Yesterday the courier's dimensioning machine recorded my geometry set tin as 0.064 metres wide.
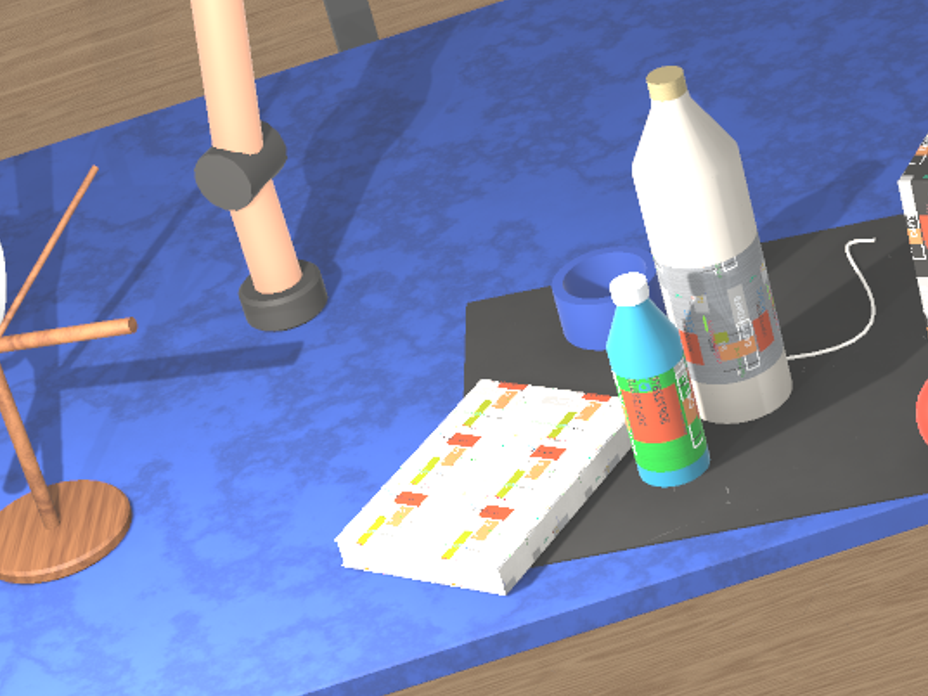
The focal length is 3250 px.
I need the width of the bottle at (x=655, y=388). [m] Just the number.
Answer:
0.06
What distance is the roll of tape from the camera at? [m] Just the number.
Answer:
2.94
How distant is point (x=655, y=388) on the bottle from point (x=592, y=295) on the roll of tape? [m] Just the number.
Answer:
0.33
